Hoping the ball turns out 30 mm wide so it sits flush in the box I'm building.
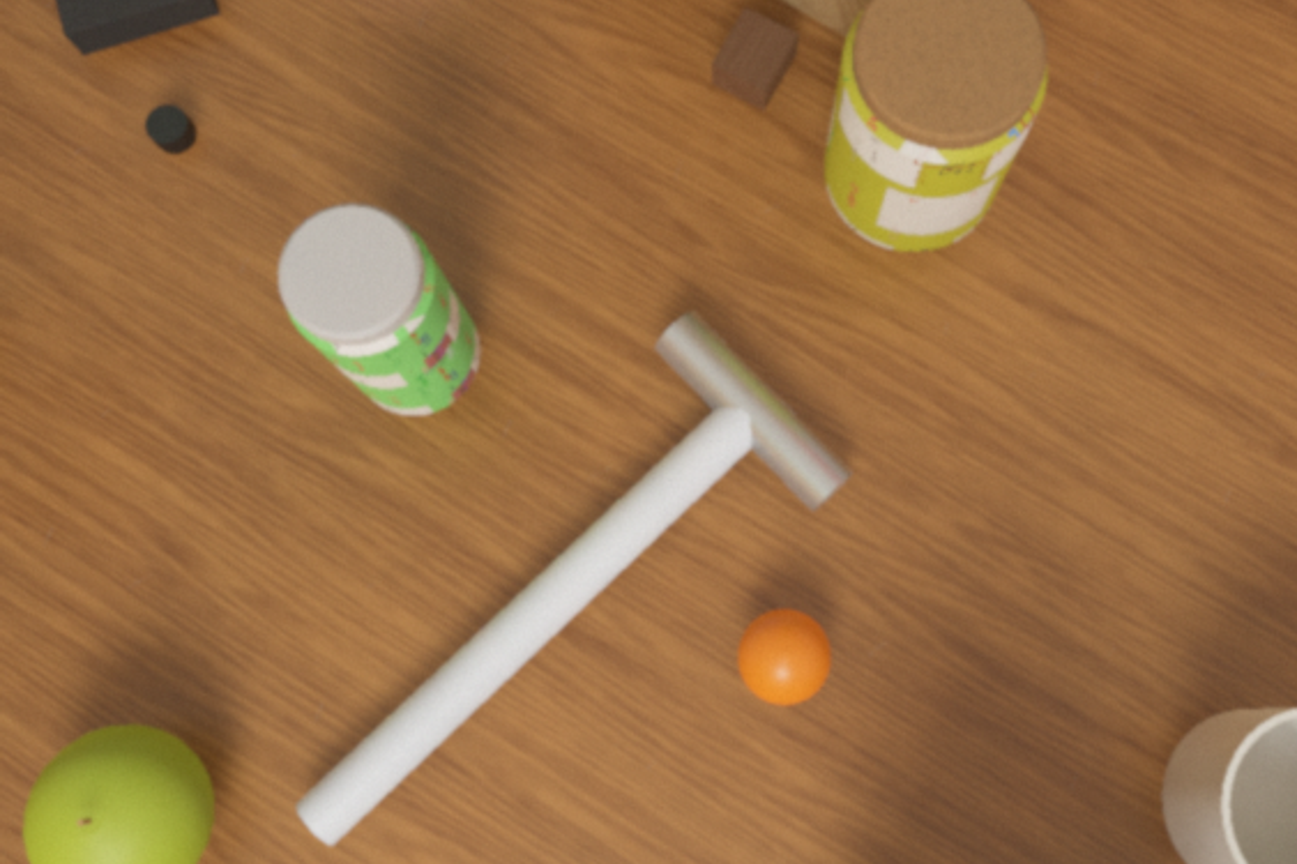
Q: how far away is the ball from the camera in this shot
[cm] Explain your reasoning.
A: Actual span ~ 4.2 cm
Edge pixels: (738, 657), (830, 657)
Span in the image = 830 - 738 = 92 px
Focal length ~ 1590 px
Depth = focal length * actual span / span in the image = 1590 * 4.2 / 92 = 72.6 cm
